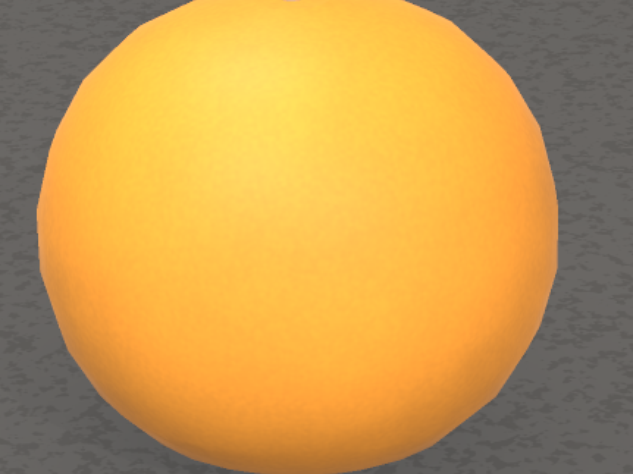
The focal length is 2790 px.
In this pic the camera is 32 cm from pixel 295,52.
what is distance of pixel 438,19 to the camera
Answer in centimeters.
That's 33.7 cm.
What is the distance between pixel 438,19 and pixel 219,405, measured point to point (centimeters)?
I get 5.5 cm.
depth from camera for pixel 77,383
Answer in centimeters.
It's 37.1 cm away.
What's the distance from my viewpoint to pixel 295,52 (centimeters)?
It's 32 cm away.
